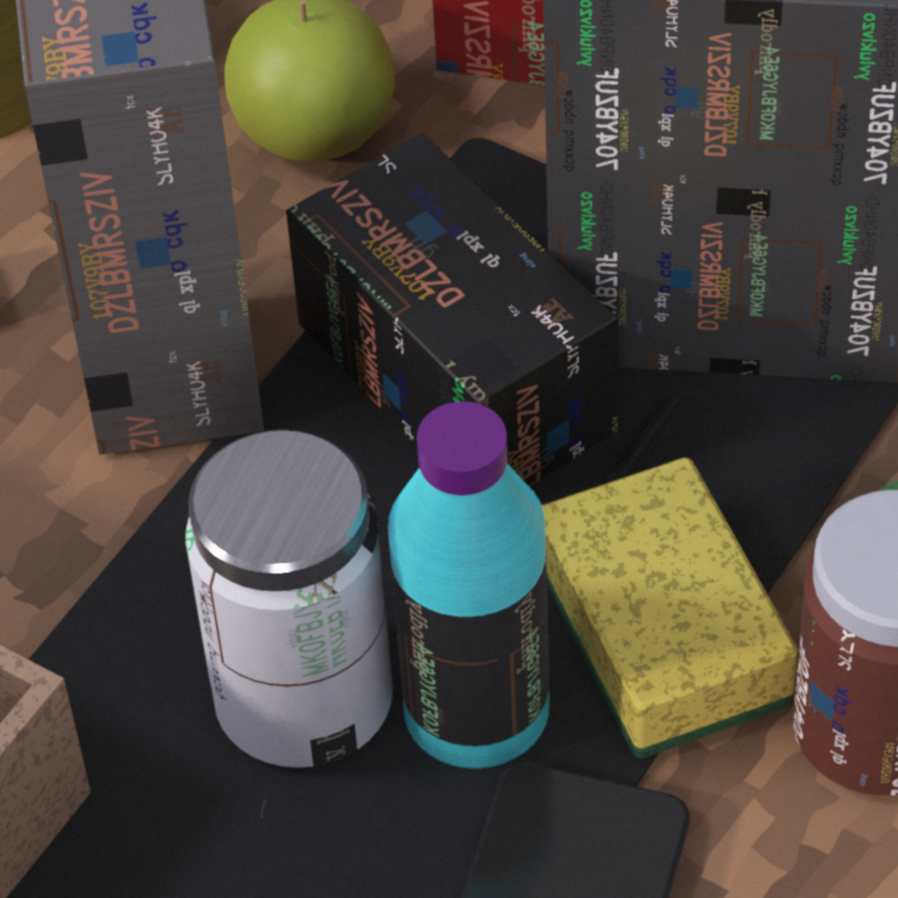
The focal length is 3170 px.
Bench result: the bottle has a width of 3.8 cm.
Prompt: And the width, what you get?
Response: 3.8 cm

